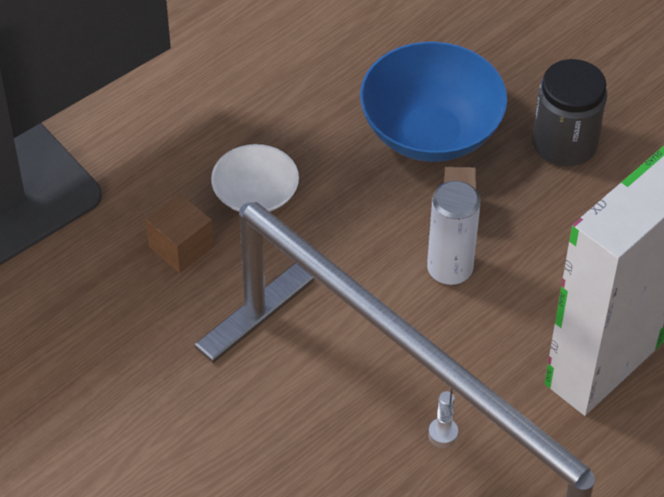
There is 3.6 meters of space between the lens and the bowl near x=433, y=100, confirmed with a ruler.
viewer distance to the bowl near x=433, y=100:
3.6 meters
